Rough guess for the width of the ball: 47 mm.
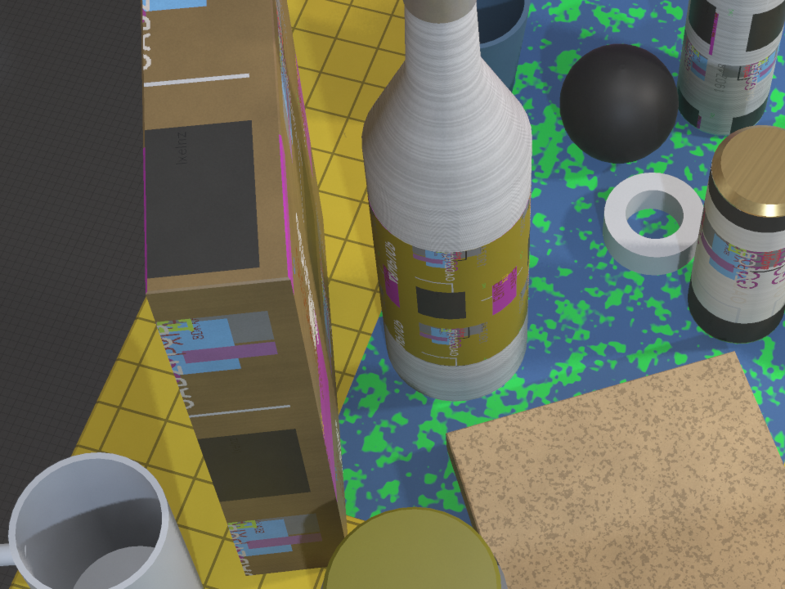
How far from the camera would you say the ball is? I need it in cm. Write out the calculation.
True size ≈ 6.5 cm
Opposite edges: (577, 145), (660, 61)
Size in the image = sqrt((660 - 577)^2 + (145 - 61)^2) = 118 px
Focal length ≈ 1730 px
Depth = focal length * true size / size in the image = 1730 * 6.5 / 118 = 95.3 cm
